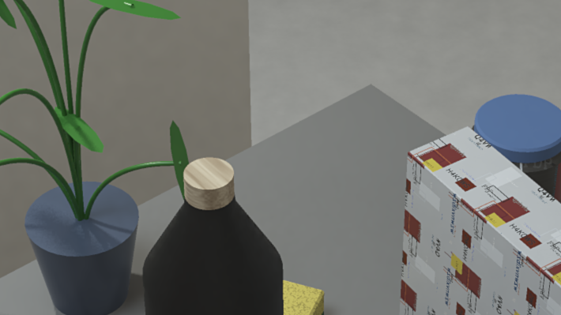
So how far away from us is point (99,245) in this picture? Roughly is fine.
~1.3 m.
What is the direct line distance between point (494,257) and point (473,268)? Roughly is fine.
~0.03 m.
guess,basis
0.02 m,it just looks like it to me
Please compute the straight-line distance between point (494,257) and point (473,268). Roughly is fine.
~0.03 m.
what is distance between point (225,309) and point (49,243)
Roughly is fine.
~0.32 m.
